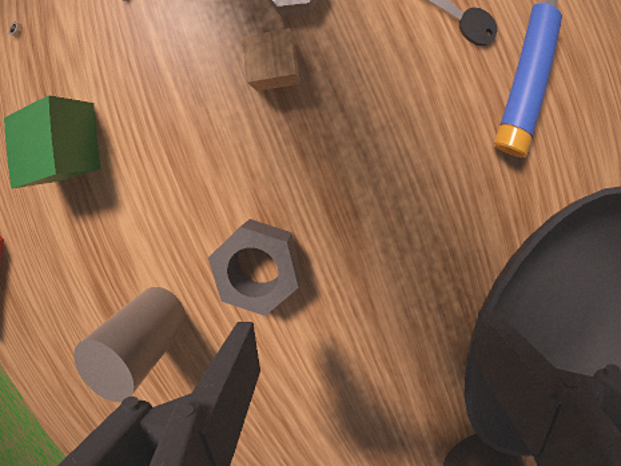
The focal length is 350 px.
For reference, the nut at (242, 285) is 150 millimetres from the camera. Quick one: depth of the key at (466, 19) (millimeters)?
125 millimetres.
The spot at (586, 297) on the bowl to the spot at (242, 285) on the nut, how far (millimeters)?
184 millimetres.
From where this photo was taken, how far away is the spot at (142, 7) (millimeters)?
134 millimetres.
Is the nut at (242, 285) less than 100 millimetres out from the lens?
No.
